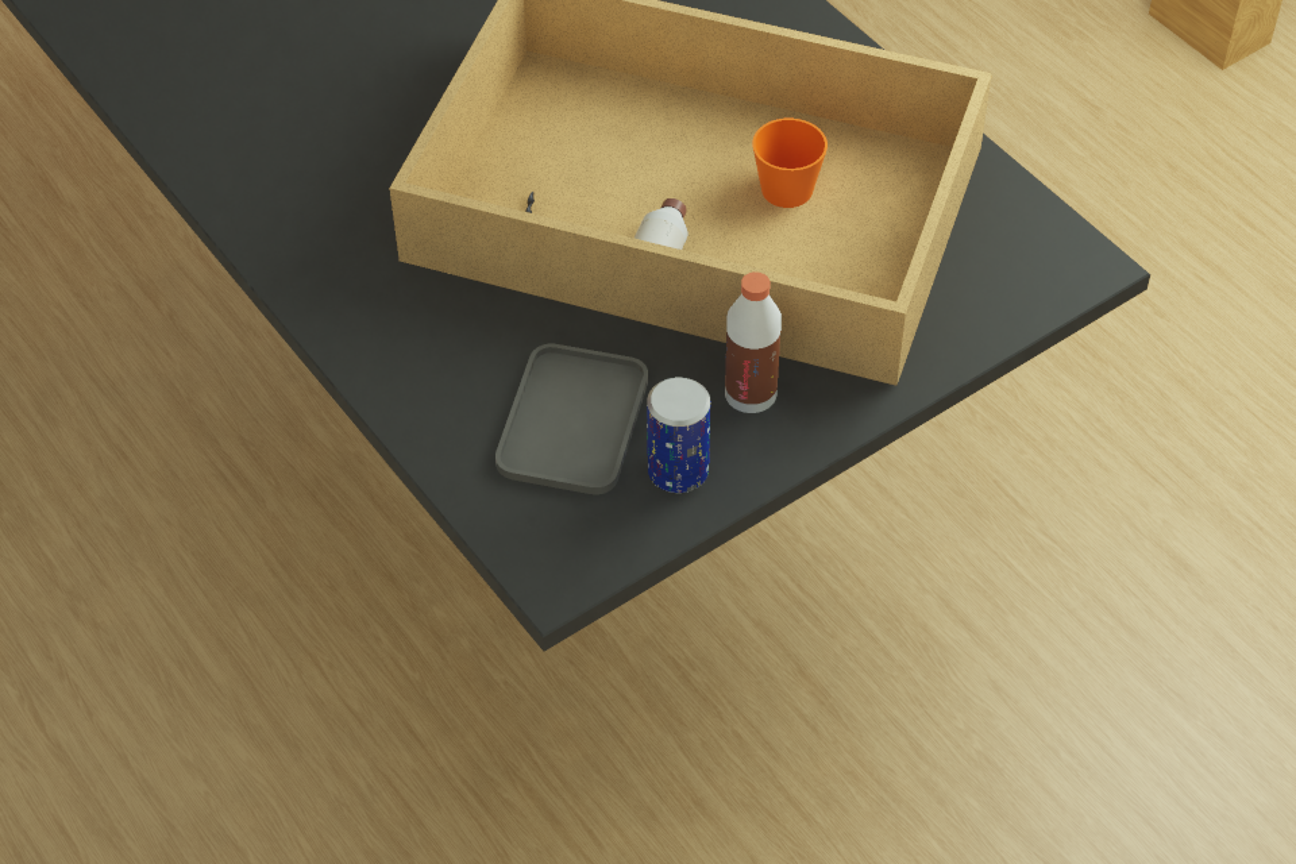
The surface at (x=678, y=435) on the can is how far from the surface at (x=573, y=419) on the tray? 0.18 m
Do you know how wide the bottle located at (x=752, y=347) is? 0.06 m
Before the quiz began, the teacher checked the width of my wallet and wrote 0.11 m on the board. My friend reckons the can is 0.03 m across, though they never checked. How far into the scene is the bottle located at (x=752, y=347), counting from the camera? 2.41 m
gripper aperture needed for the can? 0.06 m
